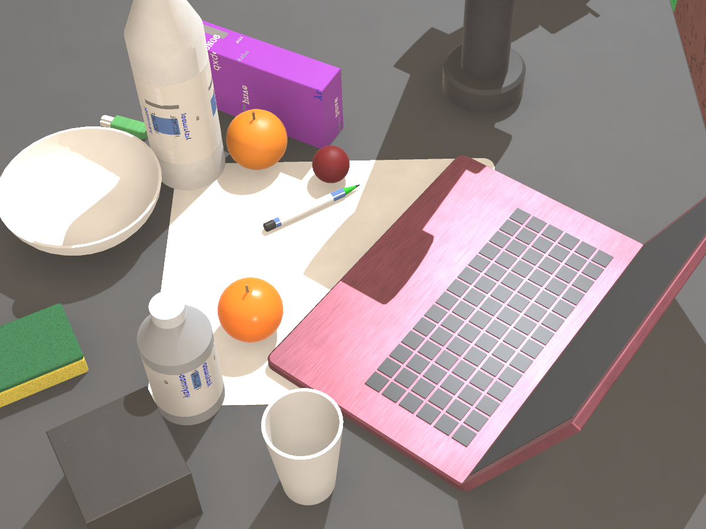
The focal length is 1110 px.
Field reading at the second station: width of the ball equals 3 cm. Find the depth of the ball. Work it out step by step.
Physical size ≈ 3.0 cm (as stated)
Opposite edges: (312, 164), (349, 164)
Size in the image = 349 - 312 = 37 px
Depth = focal length * physical size / size in the image = 1110 * 3.0 / 37 = 90.0 cm
